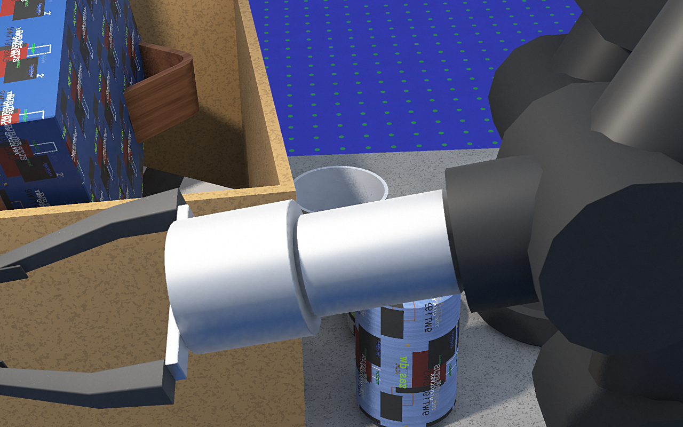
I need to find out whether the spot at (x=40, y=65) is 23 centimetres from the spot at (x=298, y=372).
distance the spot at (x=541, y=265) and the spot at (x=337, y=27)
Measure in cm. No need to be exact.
285

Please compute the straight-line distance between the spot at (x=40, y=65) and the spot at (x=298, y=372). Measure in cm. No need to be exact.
26

